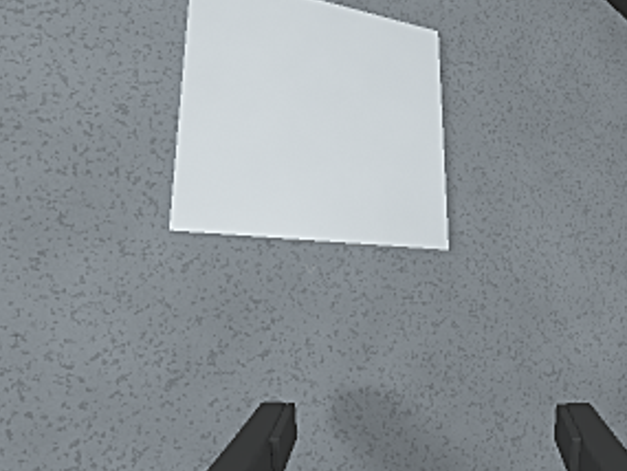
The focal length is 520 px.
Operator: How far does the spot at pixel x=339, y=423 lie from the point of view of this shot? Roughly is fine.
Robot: ~18 cm
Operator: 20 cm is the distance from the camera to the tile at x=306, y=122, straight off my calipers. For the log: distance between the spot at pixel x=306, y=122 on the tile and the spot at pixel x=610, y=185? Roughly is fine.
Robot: ~15 cm
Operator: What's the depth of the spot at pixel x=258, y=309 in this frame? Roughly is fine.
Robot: ~18 cm
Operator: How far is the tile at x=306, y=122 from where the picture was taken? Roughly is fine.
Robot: 20 cm
